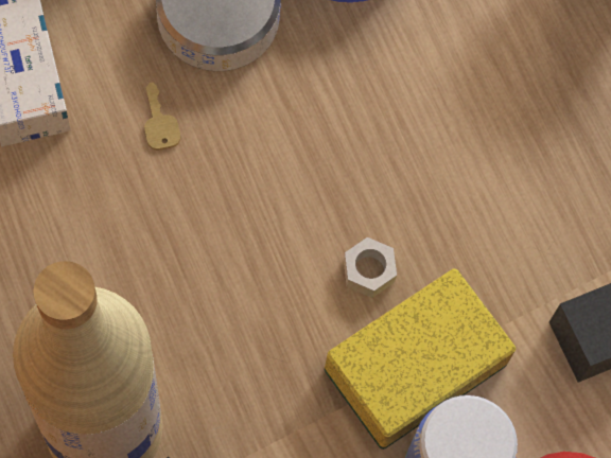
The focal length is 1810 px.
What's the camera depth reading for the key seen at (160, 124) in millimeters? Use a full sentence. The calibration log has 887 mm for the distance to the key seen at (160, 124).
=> The depth of the key seen at (160, 124) is 887 mm.
